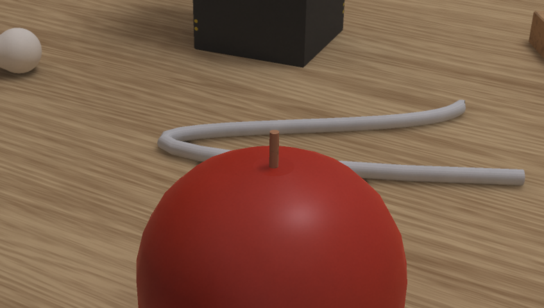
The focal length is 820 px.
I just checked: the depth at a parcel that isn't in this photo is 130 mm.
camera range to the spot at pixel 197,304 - 202 mm
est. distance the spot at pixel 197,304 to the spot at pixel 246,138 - 193 mm
